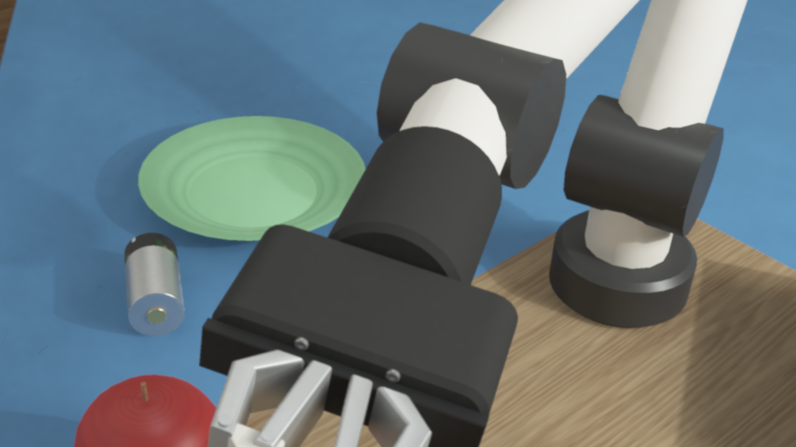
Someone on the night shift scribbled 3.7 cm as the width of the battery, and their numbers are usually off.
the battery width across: 3.1 cm.
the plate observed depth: 78.8 cm.
